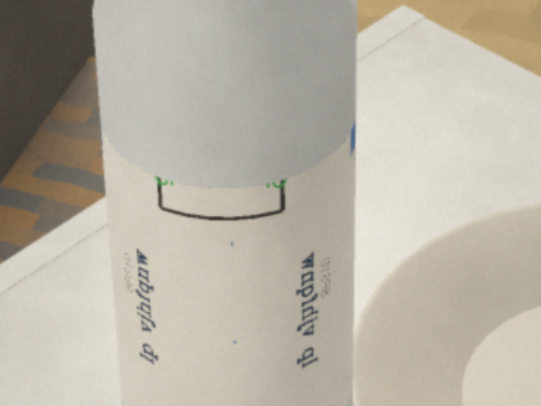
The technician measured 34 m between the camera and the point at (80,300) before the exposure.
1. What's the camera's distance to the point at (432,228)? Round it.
Maybe 36 in.
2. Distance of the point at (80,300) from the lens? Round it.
That 34 m doesn't fit this picture. I'd estimate 34 in.
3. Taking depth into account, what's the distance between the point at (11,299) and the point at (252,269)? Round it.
Approximately 8 in.
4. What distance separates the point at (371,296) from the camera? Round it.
Somewhere near 33 in.
